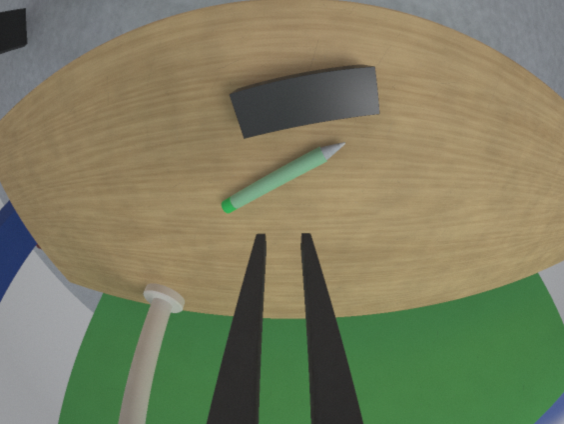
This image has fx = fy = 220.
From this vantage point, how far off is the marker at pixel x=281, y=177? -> Roughly 8.2 inches.
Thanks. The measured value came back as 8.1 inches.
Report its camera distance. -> 8.1 inches.
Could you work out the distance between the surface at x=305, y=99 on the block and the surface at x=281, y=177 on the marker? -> Roughly 3.1 inches.
